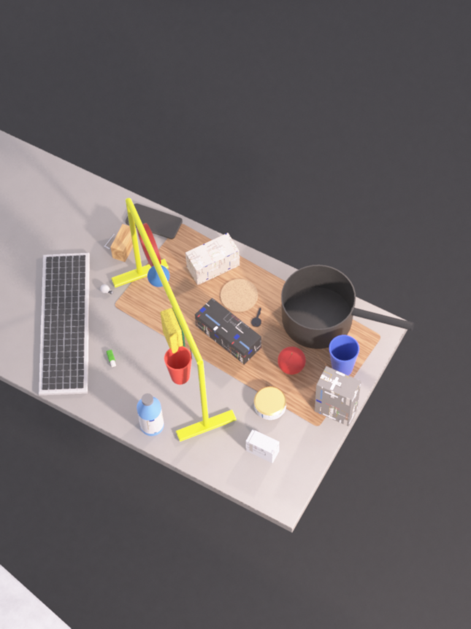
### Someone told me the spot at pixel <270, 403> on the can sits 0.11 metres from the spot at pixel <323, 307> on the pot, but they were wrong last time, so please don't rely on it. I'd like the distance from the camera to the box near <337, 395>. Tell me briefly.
Looks like 3.56 metres.

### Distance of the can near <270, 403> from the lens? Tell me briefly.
I'd estimate 3.68 metres.

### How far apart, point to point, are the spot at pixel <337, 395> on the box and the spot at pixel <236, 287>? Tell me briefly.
I'd say 0.51 metres.

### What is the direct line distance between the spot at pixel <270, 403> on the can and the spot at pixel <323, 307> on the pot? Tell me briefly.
My estimate is 0.34 metres.

